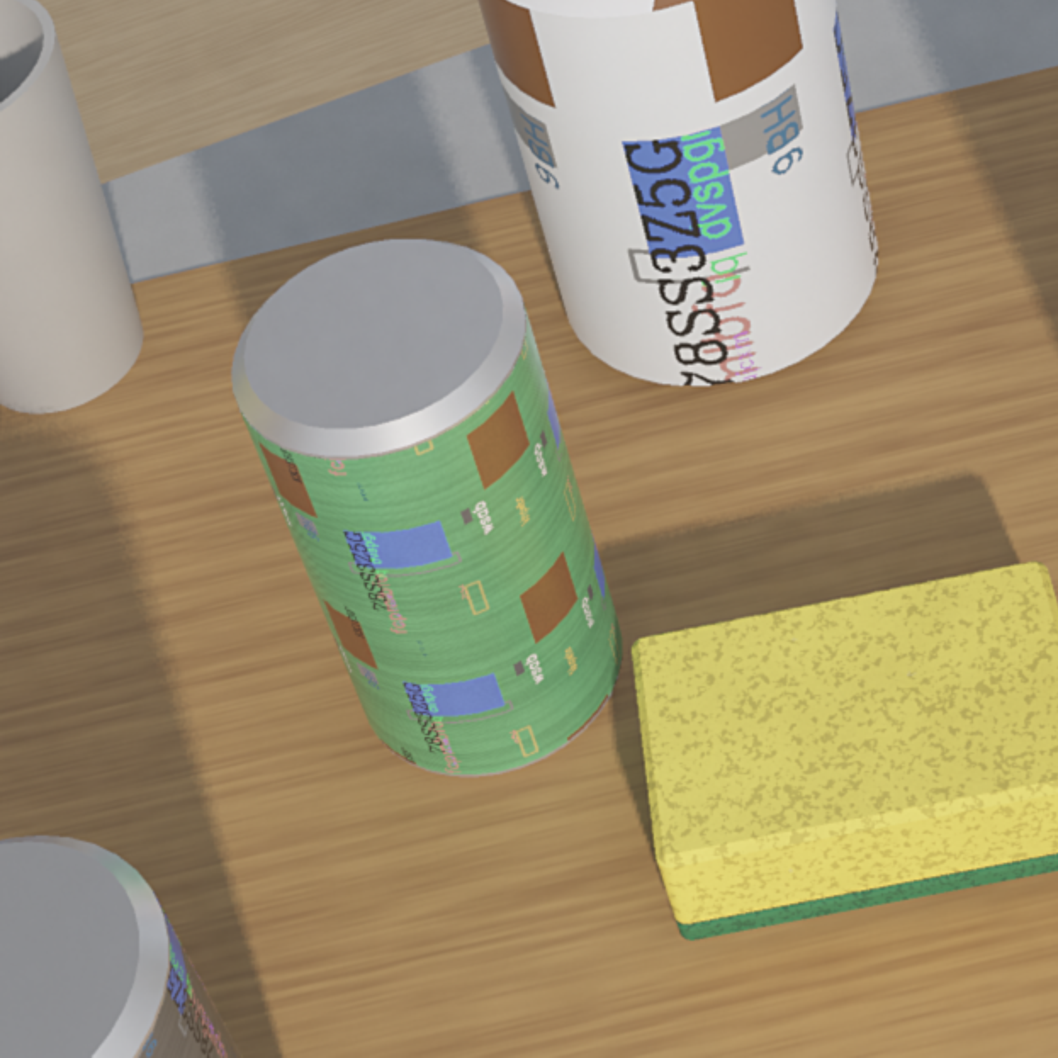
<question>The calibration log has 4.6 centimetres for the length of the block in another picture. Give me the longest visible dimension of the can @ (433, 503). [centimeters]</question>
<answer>Estimated 13.3 cm.</answer>
